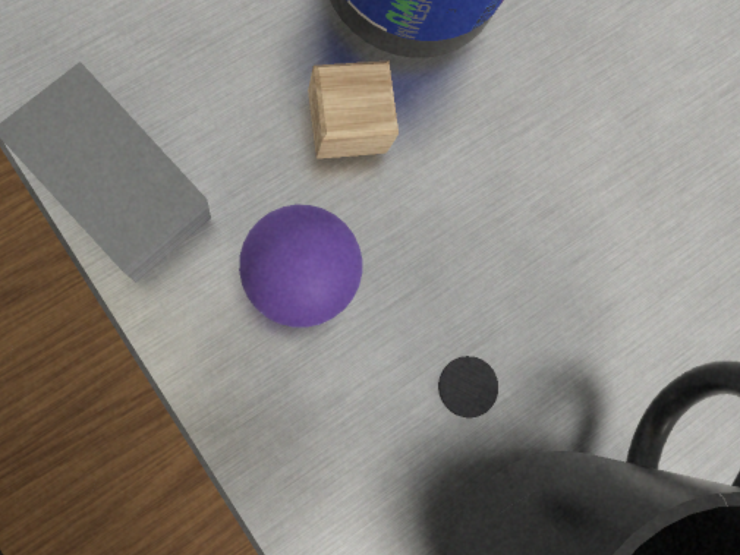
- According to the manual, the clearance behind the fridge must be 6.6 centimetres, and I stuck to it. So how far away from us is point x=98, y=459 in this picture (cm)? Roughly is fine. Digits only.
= 102
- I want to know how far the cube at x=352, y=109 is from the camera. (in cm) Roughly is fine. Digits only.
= 25
